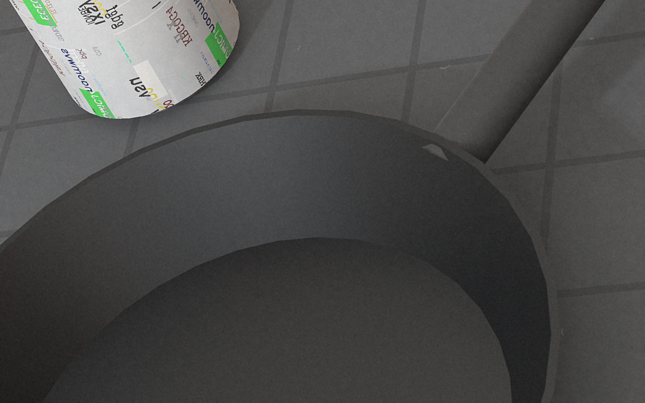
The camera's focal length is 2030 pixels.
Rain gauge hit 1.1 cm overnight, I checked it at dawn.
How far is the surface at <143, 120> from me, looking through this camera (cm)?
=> 83.1
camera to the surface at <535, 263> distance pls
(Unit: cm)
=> 65.5
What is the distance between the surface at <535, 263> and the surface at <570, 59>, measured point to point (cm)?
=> 13.8
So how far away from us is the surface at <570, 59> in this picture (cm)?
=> 76.9
